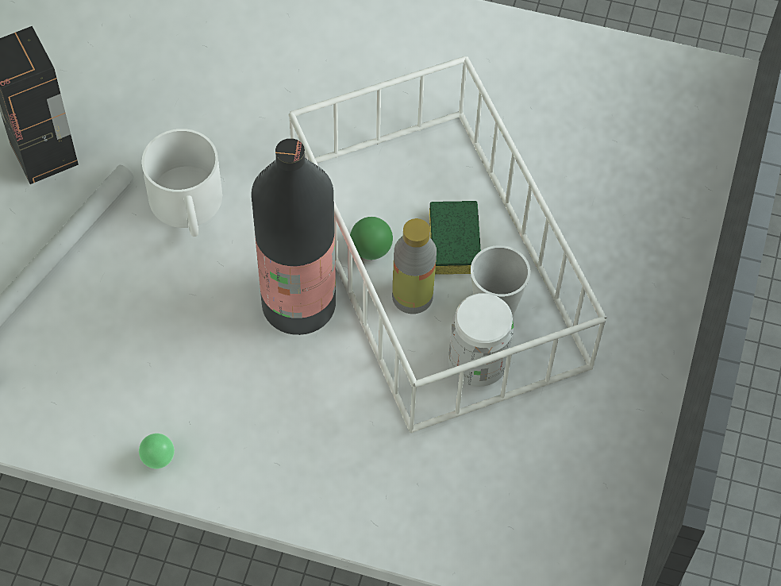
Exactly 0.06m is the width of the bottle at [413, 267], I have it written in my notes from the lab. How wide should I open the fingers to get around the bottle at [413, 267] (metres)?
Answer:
0.06m.
